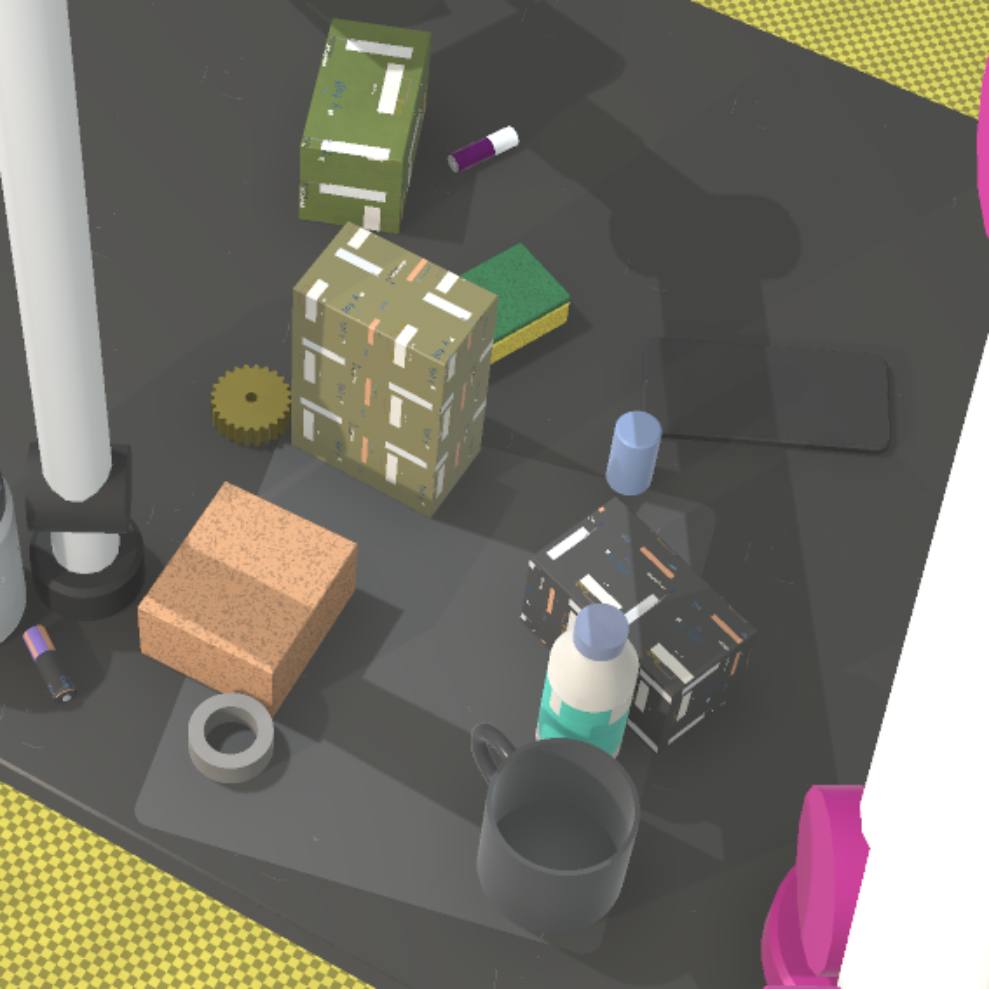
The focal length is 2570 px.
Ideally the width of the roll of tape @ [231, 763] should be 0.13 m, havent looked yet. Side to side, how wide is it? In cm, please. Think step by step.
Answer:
Depth ≈ 150.6 cm
Endpoints: (189, 737), (272, 737)
Apparent span = 272 − 189 = 83 px
Physical span = depth × apparent span ÷ focal length = 150.6 × 83 ÷ 2570 = 4.9 cm
